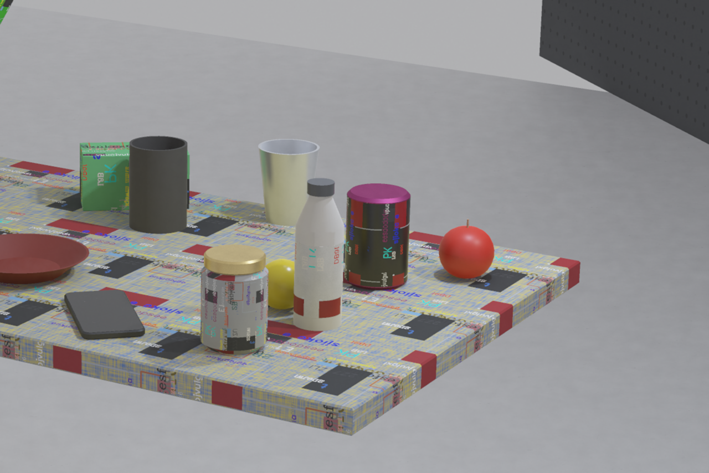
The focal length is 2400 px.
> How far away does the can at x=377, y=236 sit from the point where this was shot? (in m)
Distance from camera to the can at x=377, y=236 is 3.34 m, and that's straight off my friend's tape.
Measured from the camera, the can at x=377, y=236 is 3.34 m away.
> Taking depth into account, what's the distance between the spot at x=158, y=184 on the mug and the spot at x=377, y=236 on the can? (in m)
The 3D distance between the spot at x=158, y=184 on the mug and the spot at x=377, y=236 on the can comes to 0.41 m.
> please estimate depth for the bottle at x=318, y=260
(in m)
The range from the camera to the bottle at x=318, y=260 is 3.17 m.
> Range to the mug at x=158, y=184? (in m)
The mug at x=158, y=184 is at a depth of 3.57 m.
